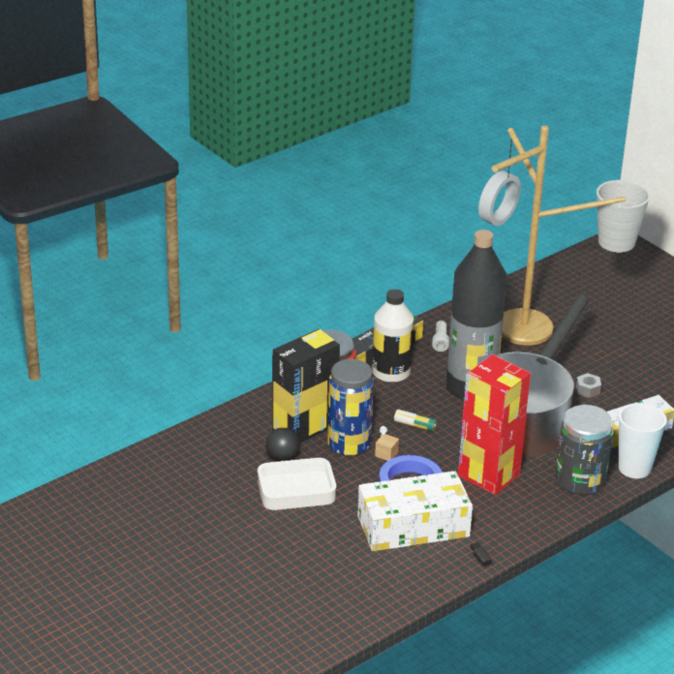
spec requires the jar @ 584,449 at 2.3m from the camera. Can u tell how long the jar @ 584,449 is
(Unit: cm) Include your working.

Depth ≈ 302.6 cm
Edges: (578, 493), (589, 405)
Size in pixels = √((589 − 578)² + (493 − 405)²) = 89 px
Focal length ≈ 1880 px
True size = depth × size in pixels / focal length = 302.6 × 89 / 1880 = 14.3 cm
